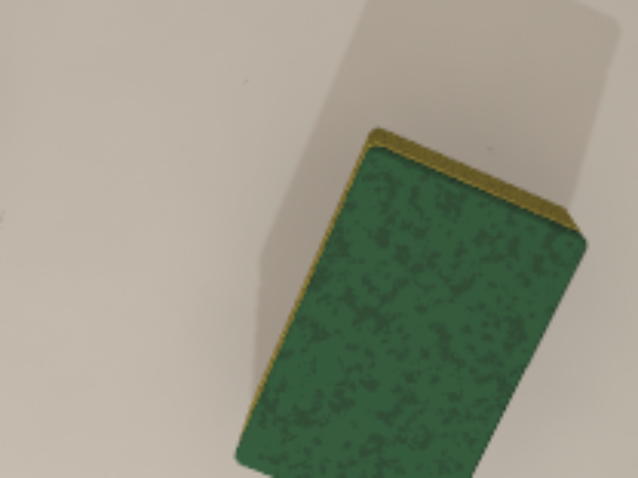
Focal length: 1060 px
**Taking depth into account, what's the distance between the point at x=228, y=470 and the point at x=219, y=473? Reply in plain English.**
About 3 millimetres.

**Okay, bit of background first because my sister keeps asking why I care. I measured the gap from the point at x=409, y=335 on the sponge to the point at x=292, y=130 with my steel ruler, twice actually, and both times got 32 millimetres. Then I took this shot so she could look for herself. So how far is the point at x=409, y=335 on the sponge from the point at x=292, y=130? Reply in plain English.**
I'll go with the given 32 millimetres.

